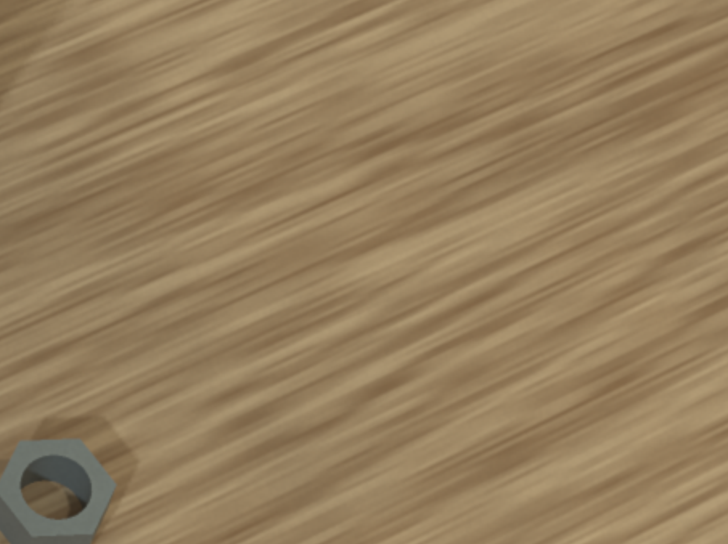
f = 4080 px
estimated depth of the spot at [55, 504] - 617mm.
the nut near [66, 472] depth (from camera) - 616mm.
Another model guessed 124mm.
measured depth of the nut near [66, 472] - 616mm.
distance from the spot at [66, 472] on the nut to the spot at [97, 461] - 6mm.
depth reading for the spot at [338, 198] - 656mm.
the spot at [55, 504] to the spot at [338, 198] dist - 75mm.
